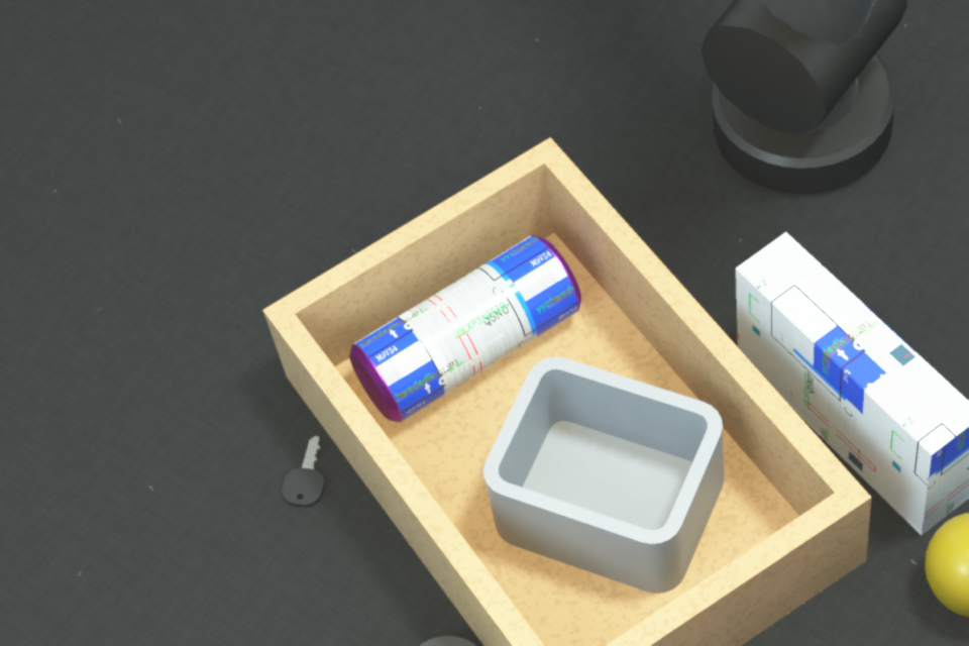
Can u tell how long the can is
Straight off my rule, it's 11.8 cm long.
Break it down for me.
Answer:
Physical size ≈ 11.8 cm, as given
There's nothing to calculate: the length is 11.8 cm.
